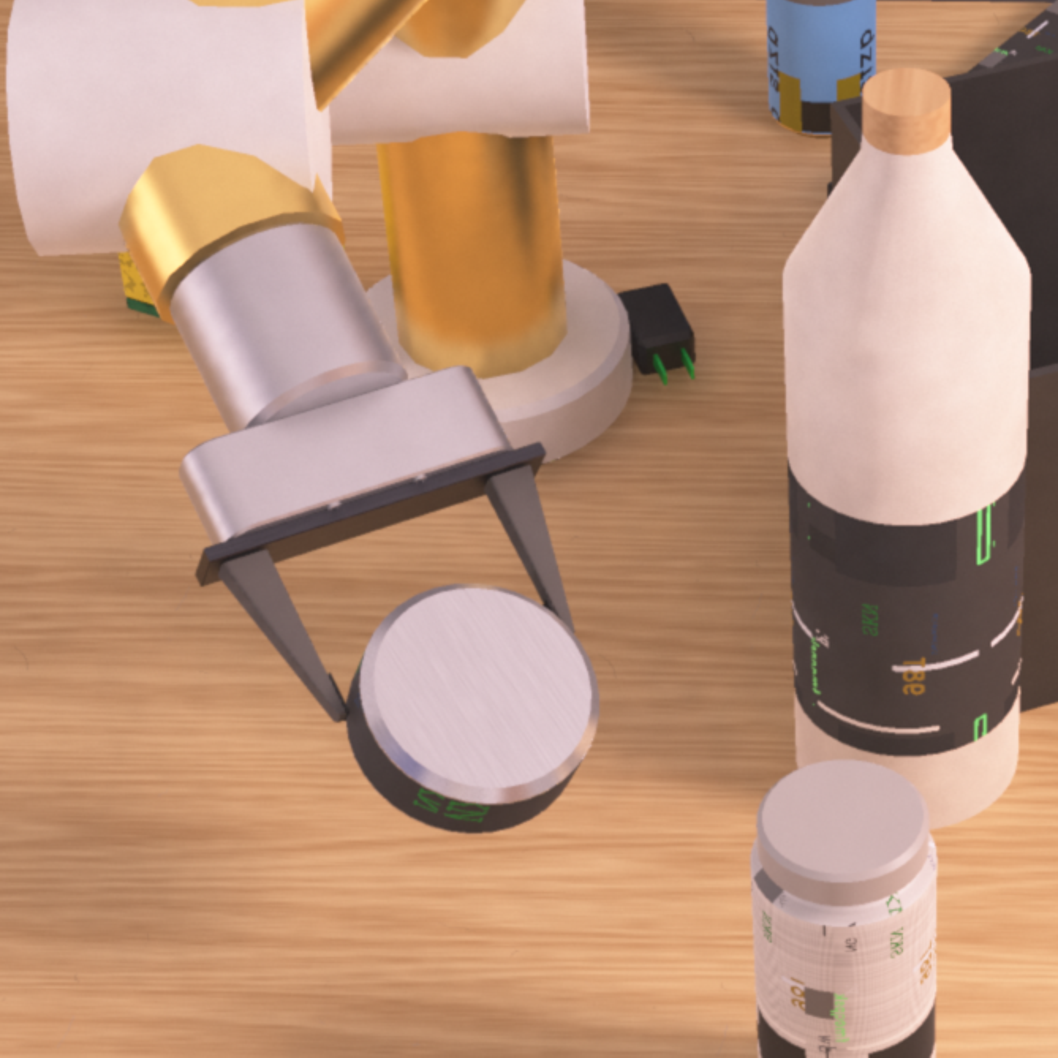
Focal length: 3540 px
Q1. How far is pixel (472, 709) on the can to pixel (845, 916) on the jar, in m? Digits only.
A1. 0.164

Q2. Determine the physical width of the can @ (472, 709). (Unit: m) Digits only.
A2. 0.084

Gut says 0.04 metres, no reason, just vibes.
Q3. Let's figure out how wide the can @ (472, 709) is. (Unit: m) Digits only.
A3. 0.084

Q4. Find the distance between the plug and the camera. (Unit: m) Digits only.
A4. 1.581

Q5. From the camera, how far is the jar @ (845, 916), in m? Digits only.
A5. 1.155

